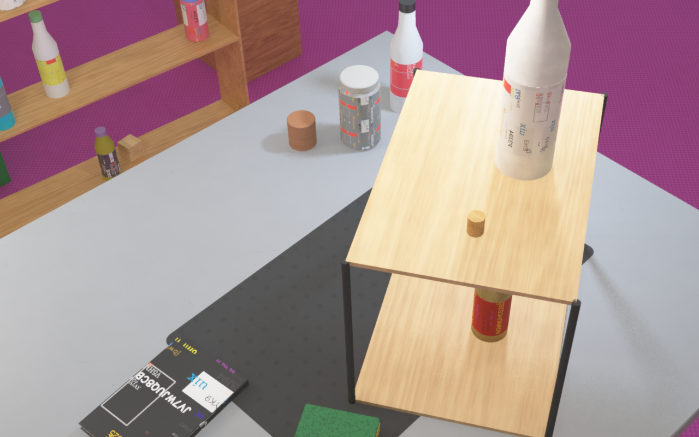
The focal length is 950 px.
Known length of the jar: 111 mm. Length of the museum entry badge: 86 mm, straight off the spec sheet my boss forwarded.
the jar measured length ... 111 mm
